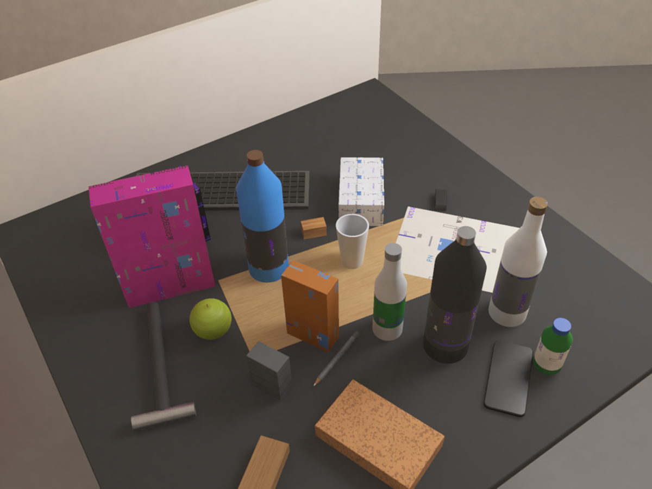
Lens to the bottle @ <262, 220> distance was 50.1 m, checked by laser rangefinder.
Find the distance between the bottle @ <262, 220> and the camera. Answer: It looks closer to 50.1 inches, so I'd double-check that 50.1 m.
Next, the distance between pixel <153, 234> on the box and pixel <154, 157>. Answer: 19.4 inches.
